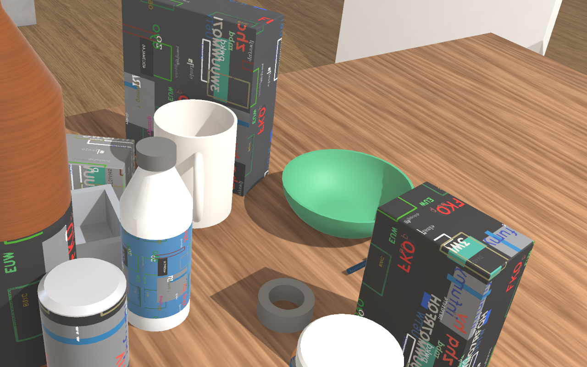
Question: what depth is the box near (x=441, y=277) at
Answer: about 476 mm

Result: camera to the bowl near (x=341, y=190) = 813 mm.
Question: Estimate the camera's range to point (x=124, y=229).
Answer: about 553 mm

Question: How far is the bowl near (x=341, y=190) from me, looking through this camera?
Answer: 813 mm

